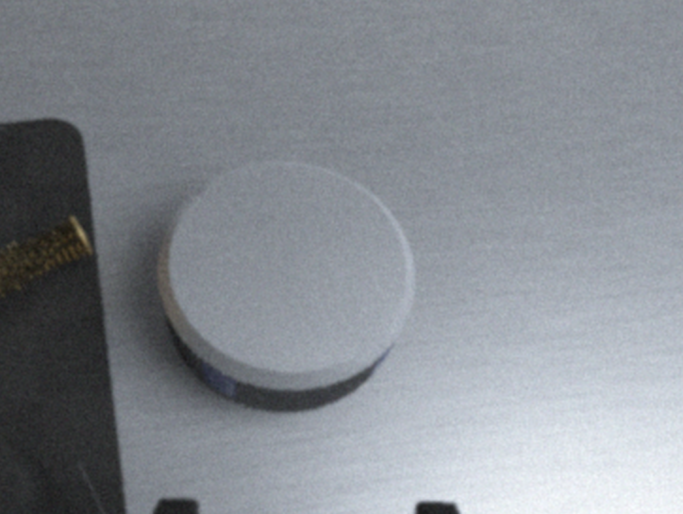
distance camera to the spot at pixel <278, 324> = 19 cm
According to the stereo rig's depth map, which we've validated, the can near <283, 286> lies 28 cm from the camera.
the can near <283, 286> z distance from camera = 28 cm
